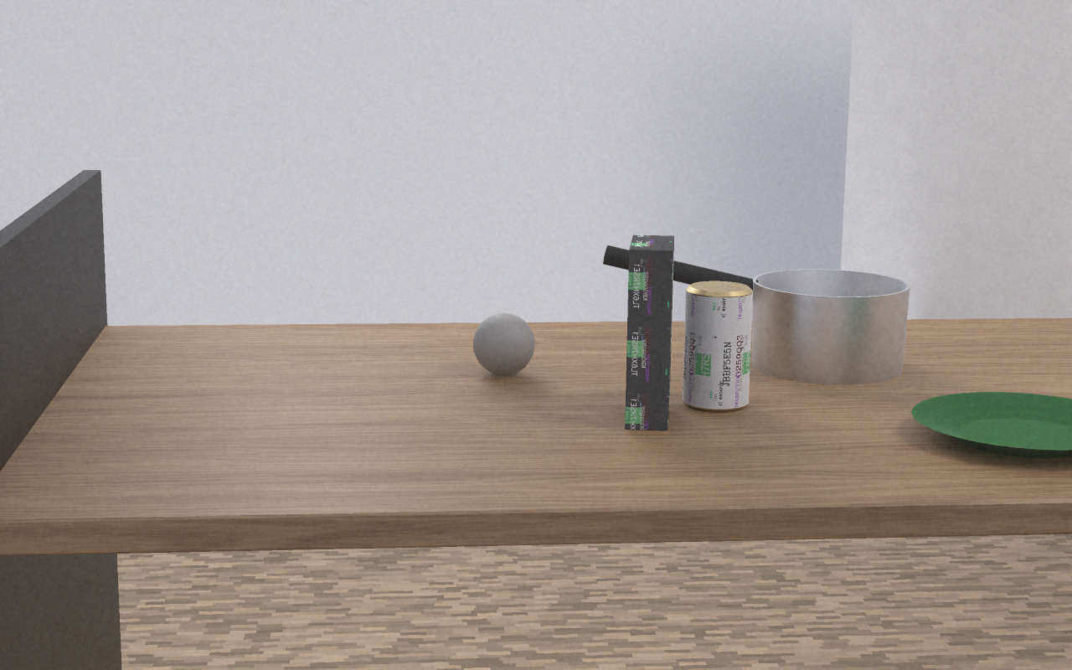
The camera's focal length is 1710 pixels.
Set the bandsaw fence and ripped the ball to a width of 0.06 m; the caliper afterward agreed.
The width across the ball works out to 0.06 m.
